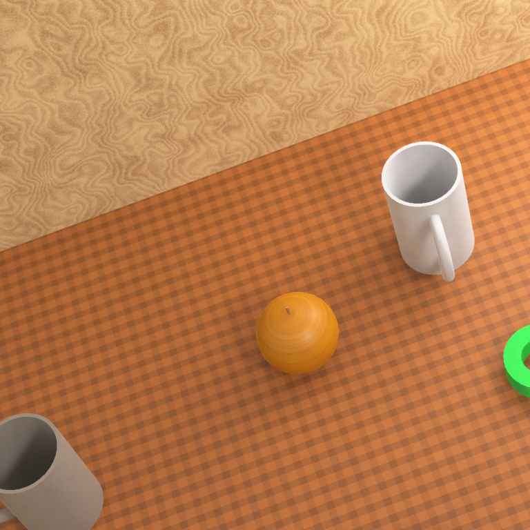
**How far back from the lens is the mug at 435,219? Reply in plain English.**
It's 114.4 cm away.

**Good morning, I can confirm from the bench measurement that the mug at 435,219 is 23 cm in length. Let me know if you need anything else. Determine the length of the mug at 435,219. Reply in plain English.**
23 cm, going by the figure you gave.

